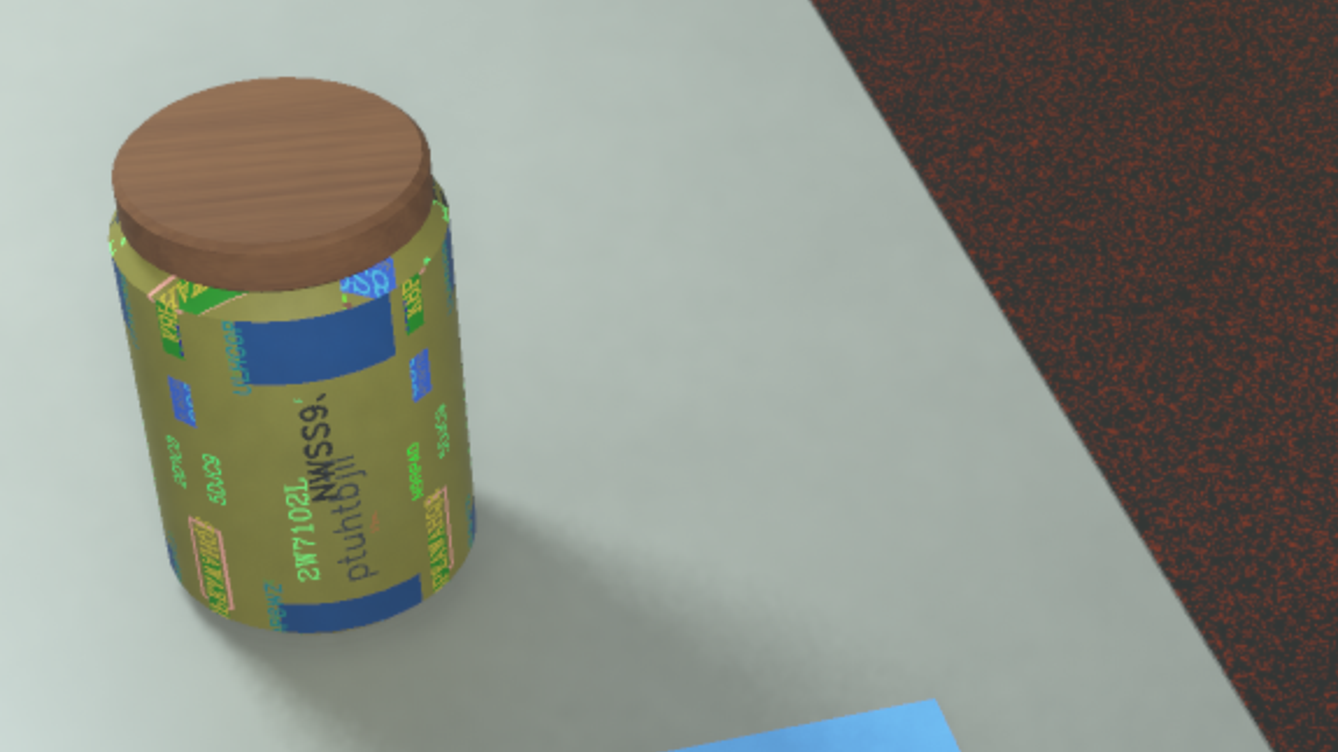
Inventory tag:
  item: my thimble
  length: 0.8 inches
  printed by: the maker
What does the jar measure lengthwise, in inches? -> 5.9
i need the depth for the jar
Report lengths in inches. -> 27.9
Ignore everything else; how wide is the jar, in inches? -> 3.4
